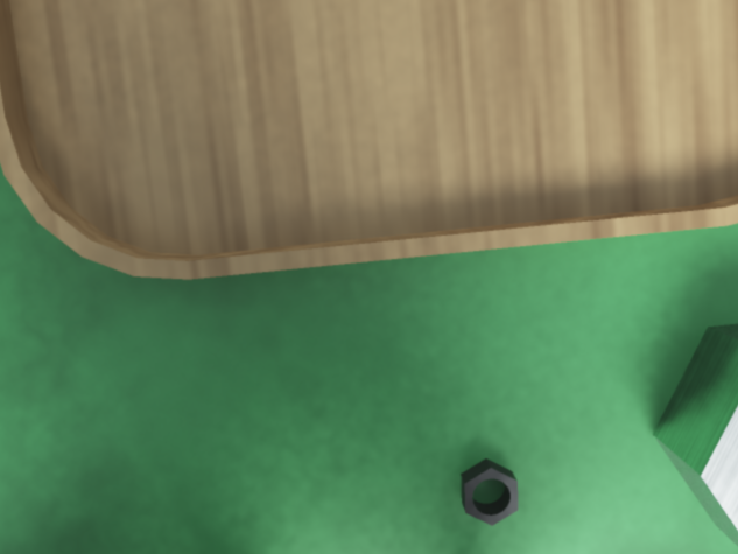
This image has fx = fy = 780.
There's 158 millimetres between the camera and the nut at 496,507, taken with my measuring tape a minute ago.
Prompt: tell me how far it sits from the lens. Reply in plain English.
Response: In camera coordinates, the nut at 496,507 has a depth of 158 millimetres.

